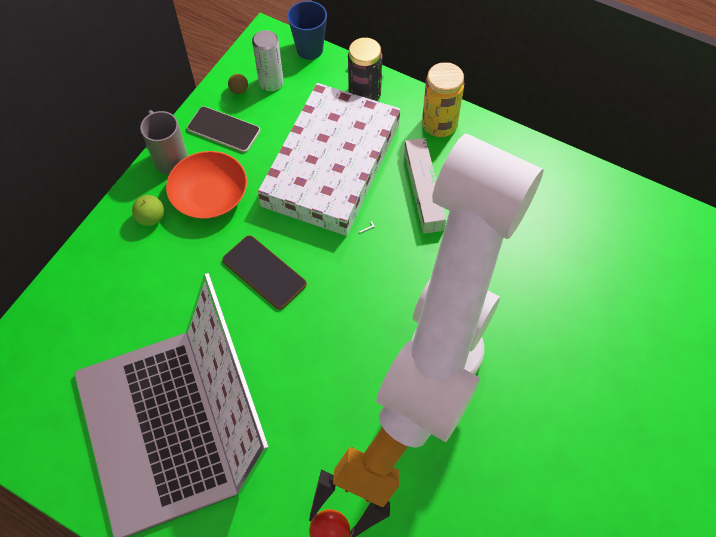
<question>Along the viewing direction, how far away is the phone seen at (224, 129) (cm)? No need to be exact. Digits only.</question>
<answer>174</answer>
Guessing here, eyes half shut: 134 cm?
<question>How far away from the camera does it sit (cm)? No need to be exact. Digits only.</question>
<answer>174</answer>
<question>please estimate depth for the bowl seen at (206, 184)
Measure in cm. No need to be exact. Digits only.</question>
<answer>168</answer>
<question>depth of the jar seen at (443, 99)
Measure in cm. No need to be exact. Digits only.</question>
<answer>162</answer>
